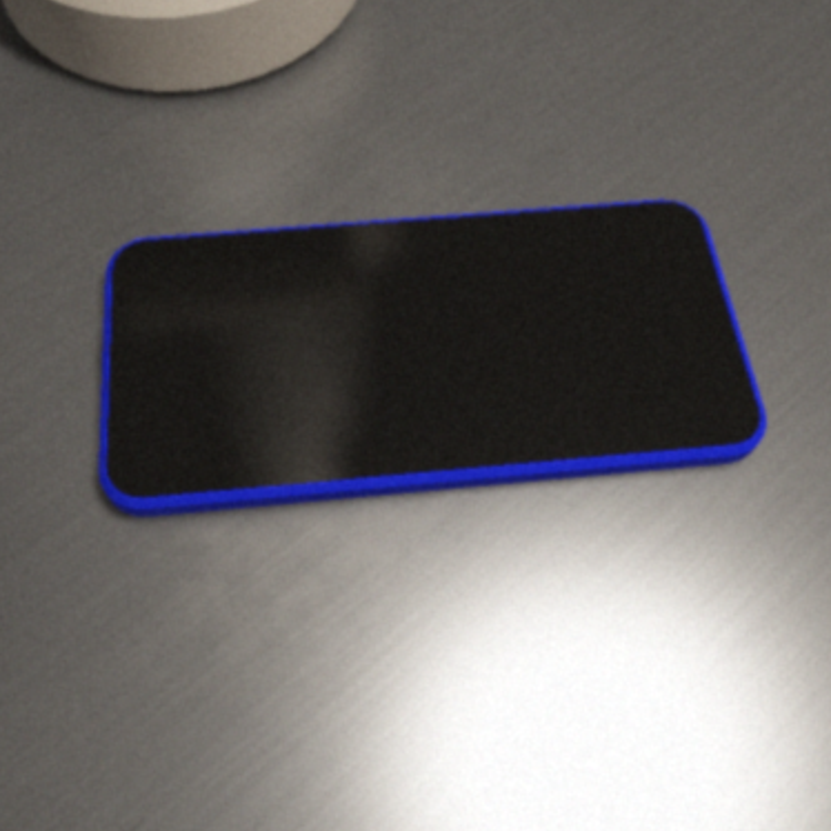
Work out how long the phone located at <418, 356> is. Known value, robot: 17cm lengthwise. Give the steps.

True span ≈ 17.0 cm, as given
No estimate is needed, so the answer is 17.0 cm.
